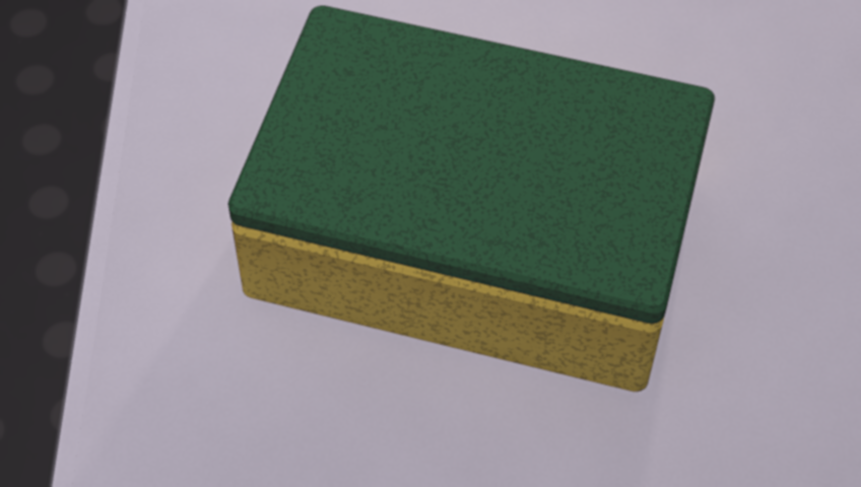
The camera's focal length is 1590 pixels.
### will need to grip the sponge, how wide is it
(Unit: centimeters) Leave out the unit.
8.7

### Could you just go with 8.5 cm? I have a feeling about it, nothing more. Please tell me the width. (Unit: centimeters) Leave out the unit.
8.7

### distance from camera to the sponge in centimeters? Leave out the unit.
31.3

